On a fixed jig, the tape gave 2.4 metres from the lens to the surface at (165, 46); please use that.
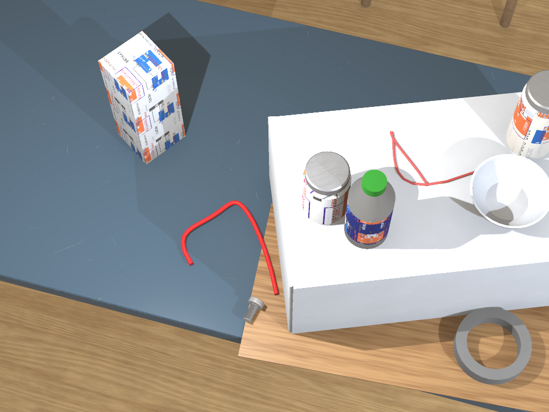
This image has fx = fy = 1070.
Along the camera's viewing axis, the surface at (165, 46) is 2.4 metres out.
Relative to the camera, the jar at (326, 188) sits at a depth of 1.81 metres.
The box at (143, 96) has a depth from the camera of 2.06 metres.
